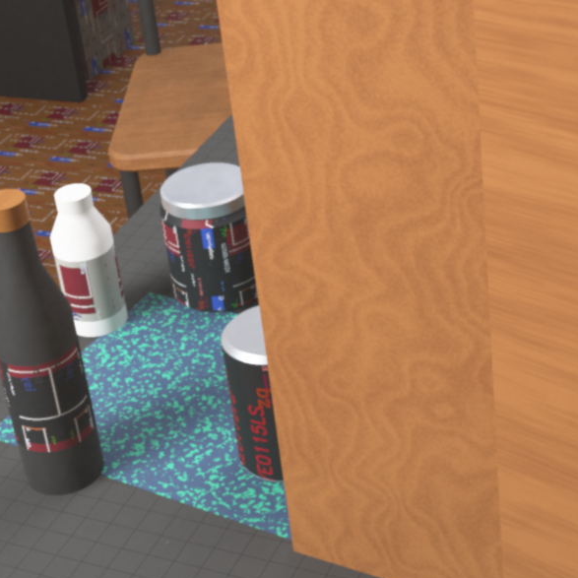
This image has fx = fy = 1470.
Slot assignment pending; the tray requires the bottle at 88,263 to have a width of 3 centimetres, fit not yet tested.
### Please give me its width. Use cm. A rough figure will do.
5 centimetres

